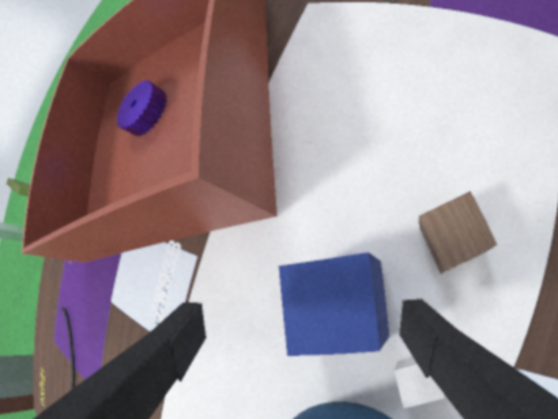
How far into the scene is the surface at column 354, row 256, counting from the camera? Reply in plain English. The depth is 133 millimetres.
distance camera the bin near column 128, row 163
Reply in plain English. Roughly 294 millimetres from the viewpoint.
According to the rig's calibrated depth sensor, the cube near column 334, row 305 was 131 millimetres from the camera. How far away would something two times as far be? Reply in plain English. Going by the figure you gave, it's 262 millimetres.
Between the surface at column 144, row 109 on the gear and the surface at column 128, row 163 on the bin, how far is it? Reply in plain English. 59 millimetres
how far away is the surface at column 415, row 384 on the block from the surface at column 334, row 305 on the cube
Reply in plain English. Straight line: 60 millimetres.
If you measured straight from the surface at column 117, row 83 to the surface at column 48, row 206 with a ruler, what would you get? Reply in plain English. It comes to 188 millimetres.
